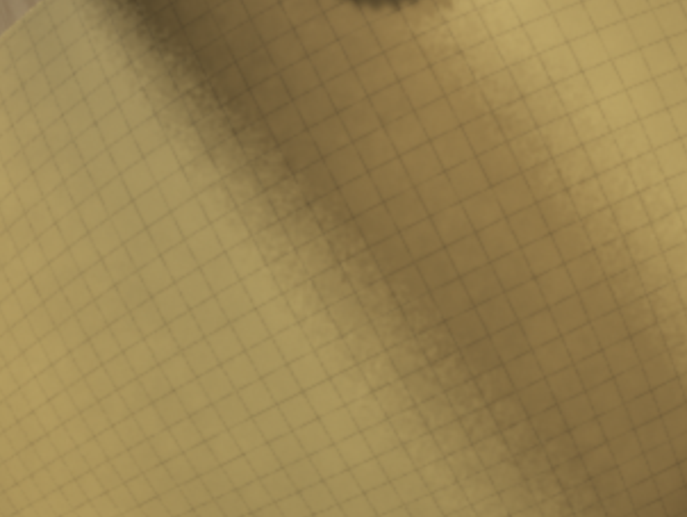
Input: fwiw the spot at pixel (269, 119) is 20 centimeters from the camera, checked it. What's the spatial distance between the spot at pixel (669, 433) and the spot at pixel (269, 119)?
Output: 17.8 centimeters.
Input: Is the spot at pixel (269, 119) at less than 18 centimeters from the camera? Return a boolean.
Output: False
